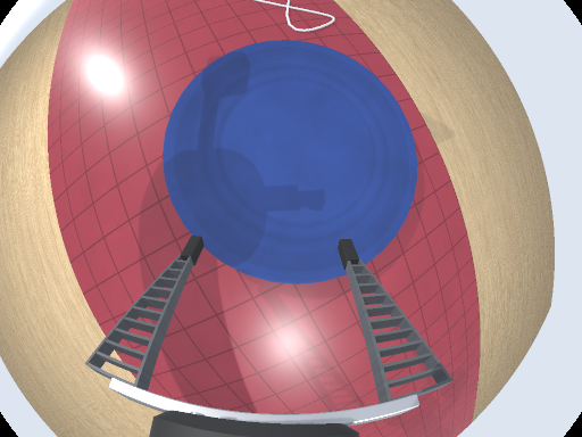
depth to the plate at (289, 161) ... 206 mm
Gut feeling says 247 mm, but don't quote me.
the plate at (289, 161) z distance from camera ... 206 mm
